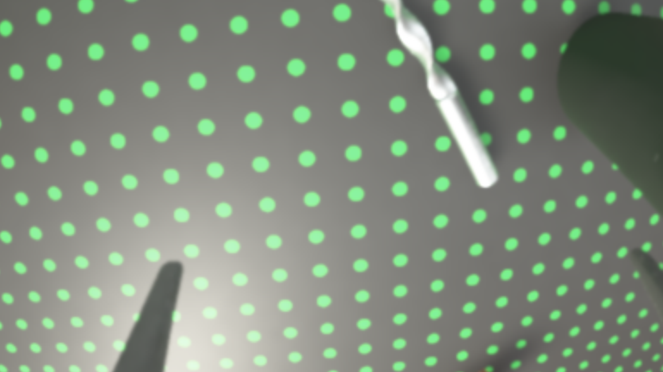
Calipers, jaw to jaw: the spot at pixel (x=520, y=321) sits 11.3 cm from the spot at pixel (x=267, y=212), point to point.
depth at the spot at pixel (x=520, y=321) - 18 cm.
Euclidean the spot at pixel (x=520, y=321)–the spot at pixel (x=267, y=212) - 11.3 cm.
